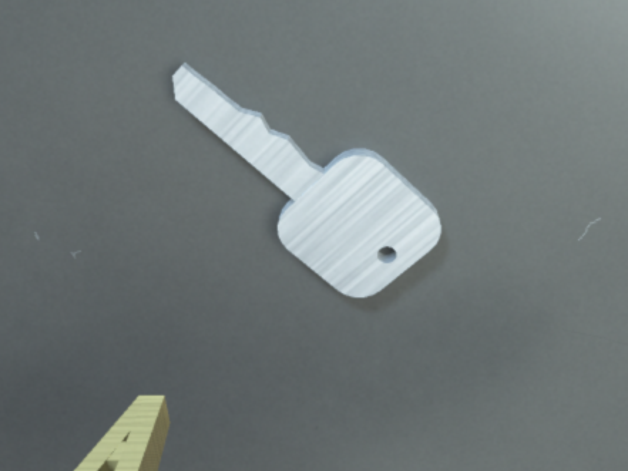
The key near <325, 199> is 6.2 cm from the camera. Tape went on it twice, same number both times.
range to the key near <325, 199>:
6.2 cm
